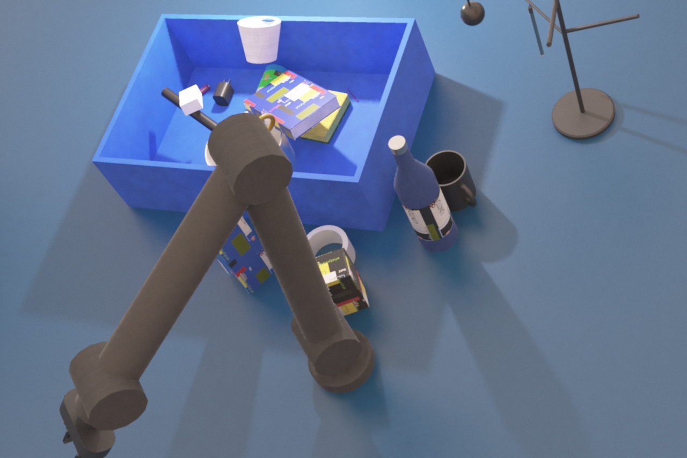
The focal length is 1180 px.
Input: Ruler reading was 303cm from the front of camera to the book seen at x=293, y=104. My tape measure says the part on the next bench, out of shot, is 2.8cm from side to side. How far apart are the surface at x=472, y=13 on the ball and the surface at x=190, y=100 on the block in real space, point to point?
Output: I get 89cm.
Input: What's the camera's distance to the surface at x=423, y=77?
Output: The depth is 310cm.
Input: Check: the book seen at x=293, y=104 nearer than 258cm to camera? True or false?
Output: False.
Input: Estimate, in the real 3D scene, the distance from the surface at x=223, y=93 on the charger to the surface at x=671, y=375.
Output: It comes to 148cm.
